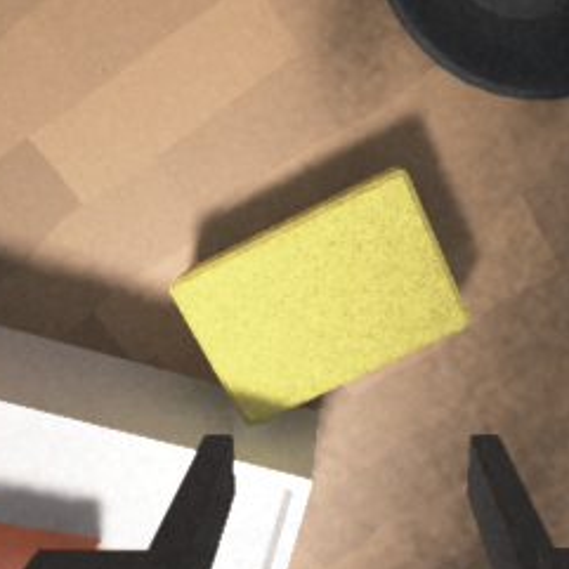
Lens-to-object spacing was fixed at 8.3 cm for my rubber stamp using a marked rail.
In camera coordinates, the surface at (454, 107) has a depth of 28.6 cm.
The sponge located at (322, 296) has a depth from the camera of 26.2 cm.
